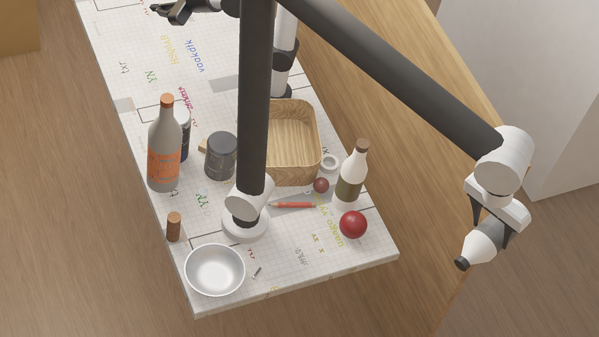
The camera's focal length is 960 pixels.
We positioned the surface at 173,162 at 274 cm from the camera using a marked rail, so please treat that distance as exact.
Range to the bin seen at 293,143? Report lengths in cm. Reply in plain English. Seen from the camera, the bin seen at 293,143 lies at a depth of 302 cm.
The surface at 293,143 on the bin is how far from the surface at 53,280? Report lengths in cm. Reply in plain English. A straight line from the surface at 293,143 on the bin to the surface at 53,280 would be 137 cm long.
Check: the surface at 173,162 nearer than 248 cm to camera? No.
